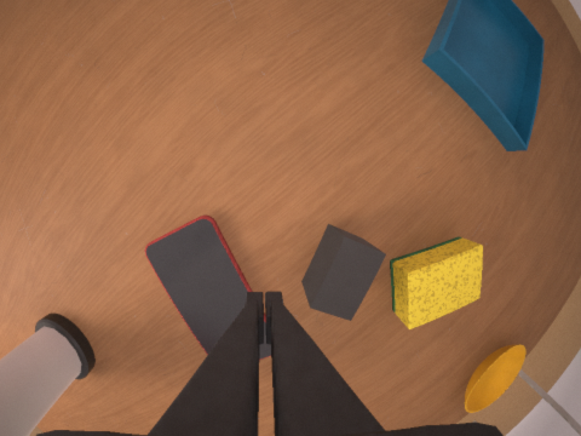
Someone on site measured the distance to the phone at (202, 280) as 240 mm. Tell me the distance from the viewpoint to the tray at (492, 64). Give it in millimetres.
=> 239 mm
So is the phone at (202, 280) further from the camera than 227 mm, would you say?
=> Yes
